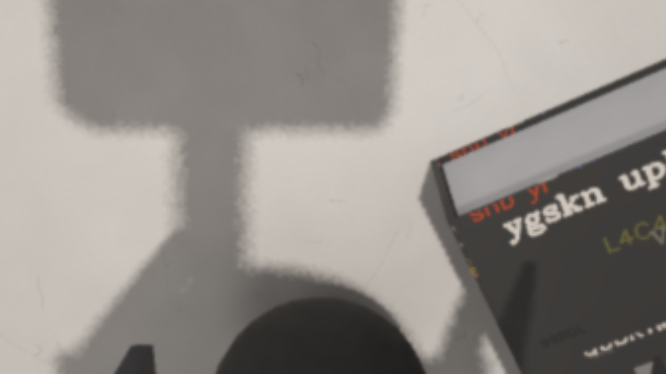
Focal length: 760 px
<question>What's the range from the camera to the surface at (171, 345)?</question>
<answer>Approx. 22.3 cm</answer>
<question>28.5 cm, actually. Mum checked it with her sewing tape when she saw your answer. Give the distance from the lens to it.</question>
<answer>28.5 cm</answer>
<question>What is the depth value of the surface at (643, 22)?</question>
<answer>Approx. 23.1 cm</answer>
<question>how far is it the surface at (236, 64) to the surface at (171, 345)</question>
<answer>Approx. 11.2 cm</answer>
